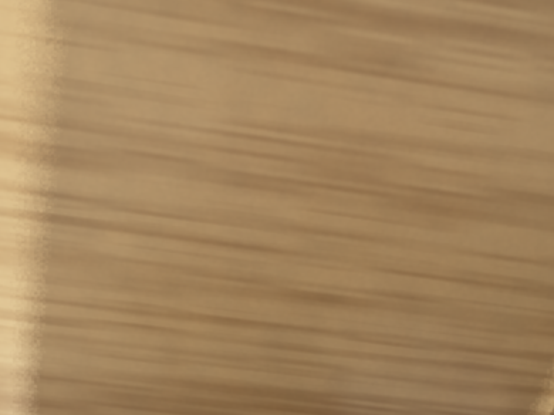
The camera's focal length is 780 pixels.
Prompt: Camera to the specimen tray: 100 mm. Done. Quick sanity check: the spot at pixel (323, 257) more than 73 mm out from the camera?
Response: yes

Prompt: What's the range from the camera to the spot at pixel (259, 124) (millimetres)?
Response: about 84 mm

